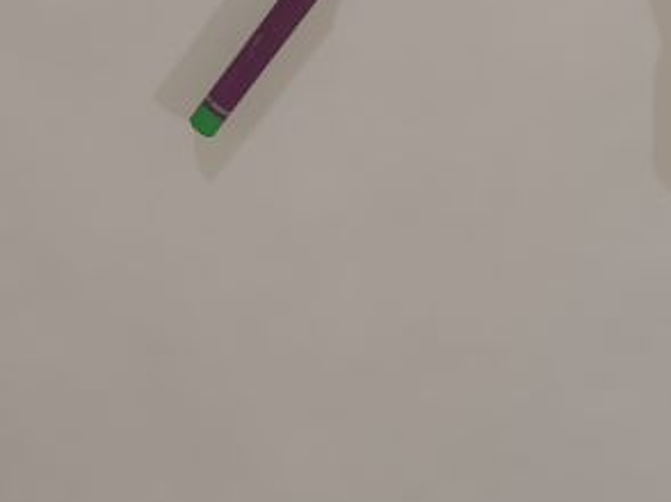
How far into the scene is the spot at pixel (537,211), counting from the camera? 40.4 cm
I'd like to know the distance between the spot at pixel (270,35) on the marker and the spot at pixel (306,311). 12.5 cm
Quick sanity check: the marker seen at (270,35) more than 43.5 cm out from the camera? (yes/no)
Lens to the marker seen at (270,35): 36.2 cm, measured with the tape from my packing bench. no
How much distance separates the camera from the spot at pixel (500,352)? 43 cm
